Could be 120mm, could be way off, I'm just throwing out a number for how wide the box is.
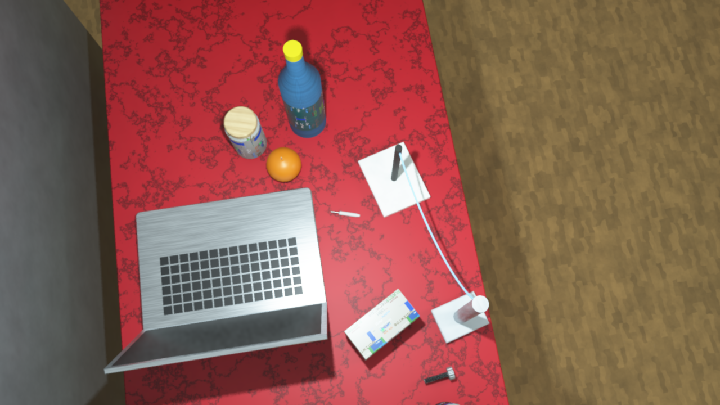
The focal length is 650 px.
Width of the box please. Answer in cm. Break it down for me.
Depth ≈ 115.5 cm
Endpoints: (370, 310), (393, 338)
Size in pixels = √((393 − 370)² + (338 − 310)²) = 36 px
True size = depth × size in pixels ÷ focal length = 115.5 × 36 ÷ 650 = 6.4 cm
